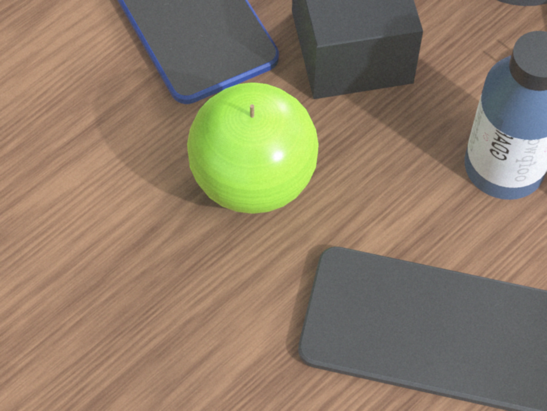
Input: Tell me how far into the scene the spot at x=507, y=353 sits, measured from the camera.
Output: Around 28 inches
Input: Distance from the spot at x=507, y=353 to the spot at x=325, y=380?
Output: Around 4 inches
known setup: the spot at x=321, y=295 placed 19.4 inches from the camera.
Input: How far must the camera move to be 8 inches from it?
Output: 11.4 inches
